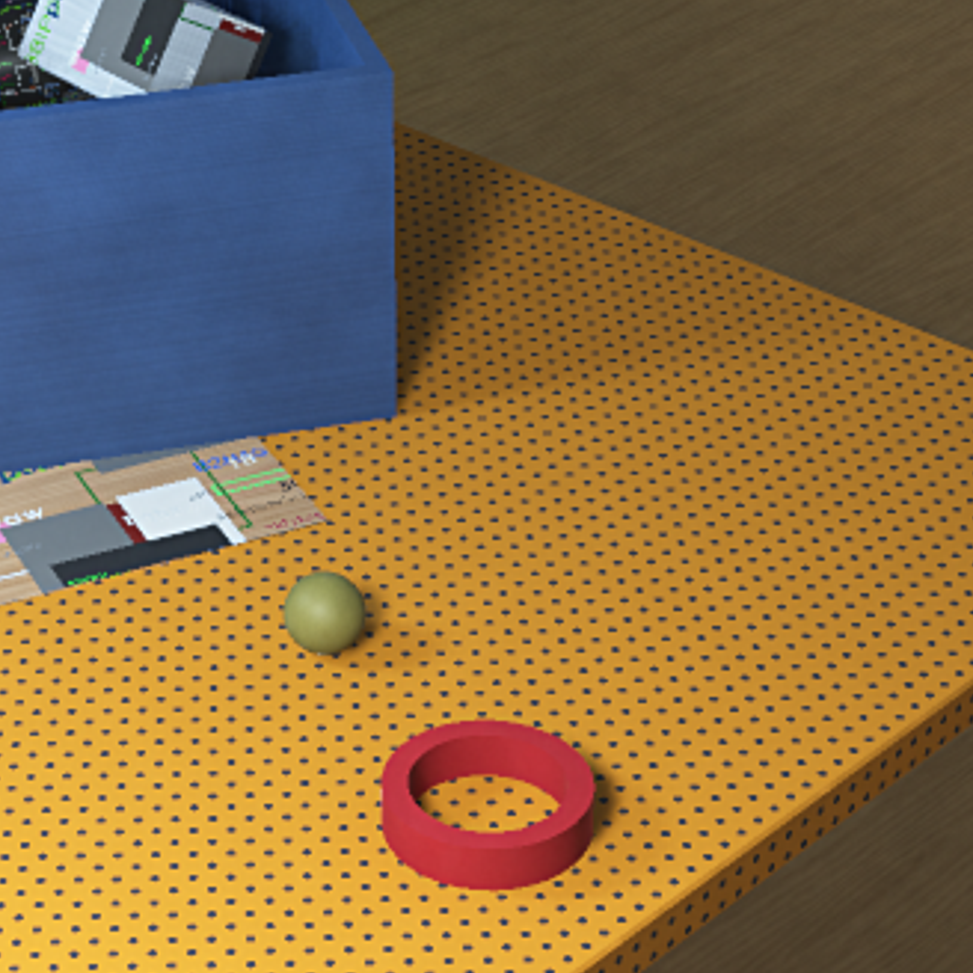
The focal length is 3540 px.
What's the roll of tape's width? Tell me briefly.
0.1 m wide.

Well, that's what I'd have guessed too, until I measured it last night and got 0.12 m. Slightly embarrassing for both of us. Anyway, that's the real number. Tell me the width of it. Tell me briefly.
Using the given value, 0.12 m.

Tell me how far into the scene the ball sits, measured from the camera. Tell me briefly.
The depth is 2.22 m.

